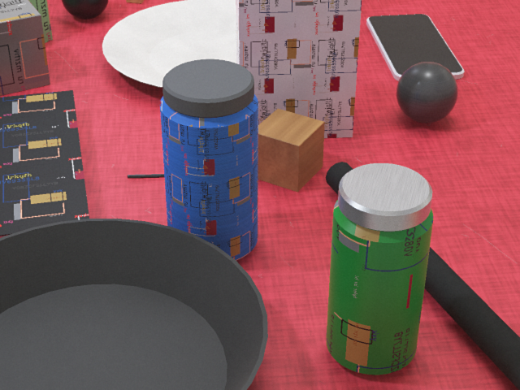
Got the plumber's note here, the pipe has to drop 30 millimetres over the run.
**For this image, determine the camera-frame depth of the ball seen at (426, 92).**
883 millimetres

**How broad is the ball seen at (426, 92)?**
56 millimetres

